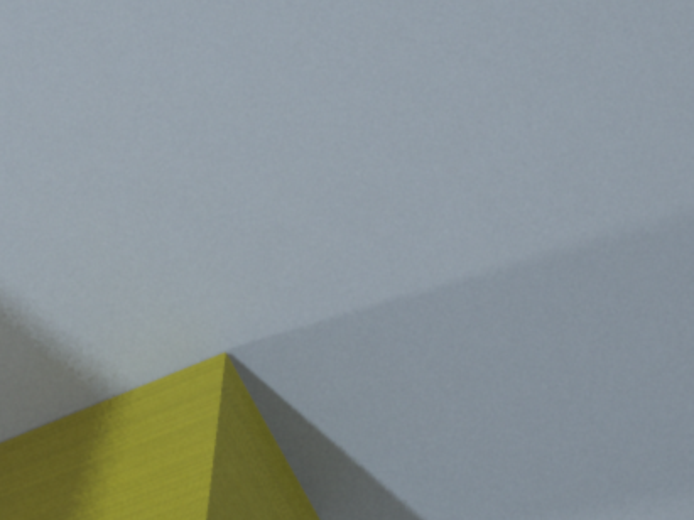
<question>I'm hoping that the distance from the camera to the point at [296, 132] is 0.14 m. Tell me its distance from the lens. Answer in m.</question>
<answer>0.142 m.</answer>
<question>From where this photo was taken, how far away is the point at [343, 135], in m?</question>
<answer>0.143 m.</answer>
